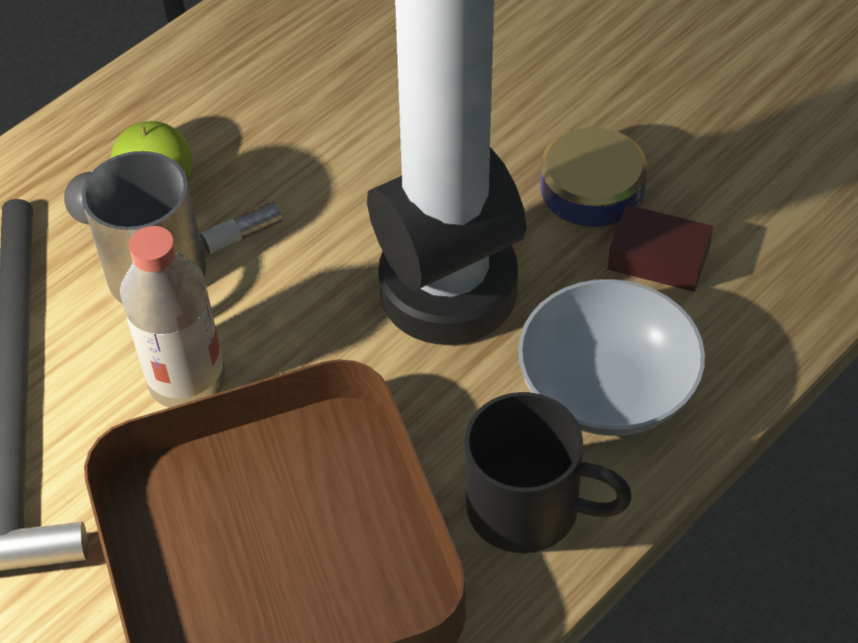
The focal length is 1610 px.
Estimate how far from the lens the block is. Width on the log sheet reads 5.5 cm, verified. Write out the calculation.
True size ≈ 5.5 cm (your figure)
Opposite edges: (614, 236), (704, 259)
Size in pixels = sqrt((704 - 614)^2 + (259 - 236)^2) = 93 px
Depth = focal length * true size / size in pixels = 1610 * 5.5 / 93 = 95.2 cm
